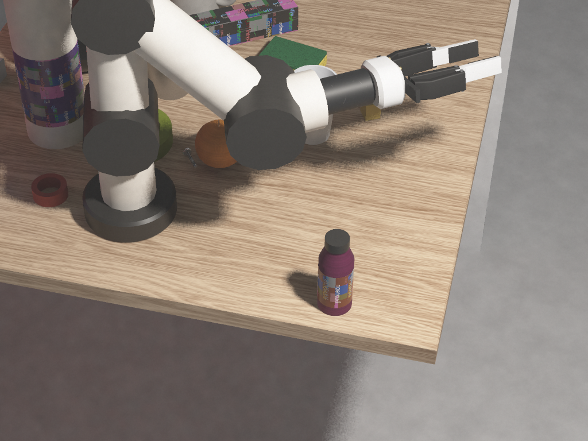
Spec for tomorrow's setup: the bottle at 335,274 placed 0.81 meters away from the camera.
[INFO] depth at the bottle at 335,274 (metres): 1.51
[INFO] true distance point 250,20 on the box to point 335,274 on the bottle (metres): 0.58
